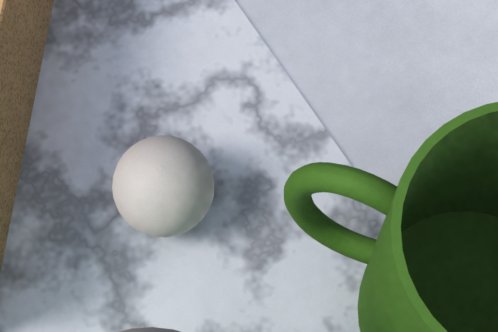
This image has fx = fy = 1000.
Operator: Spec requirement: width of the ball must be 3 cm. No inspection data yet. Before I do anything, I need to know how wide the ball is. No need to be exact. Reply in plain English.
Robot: Around 4 cm across.
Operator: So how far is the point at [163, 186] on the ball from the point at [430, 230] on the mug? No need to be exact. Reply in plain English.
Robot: I'd say 11 cm.
